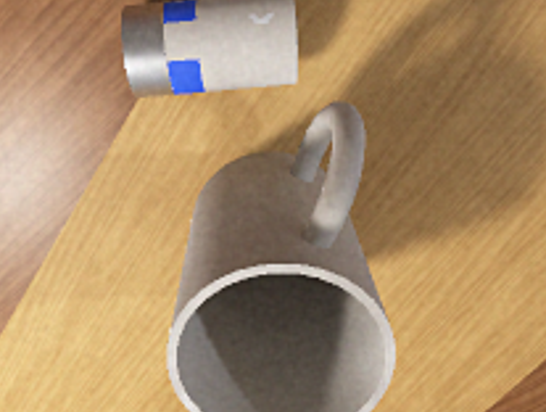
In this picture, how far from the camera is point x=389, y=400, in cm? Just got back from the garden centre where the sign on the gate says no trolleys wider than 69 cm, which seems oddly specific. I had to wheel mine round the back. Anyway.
31.8 cm.
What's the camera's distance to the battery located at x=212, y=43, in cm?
20.9 cm.
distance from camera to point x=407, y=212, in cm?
27.5 cm.
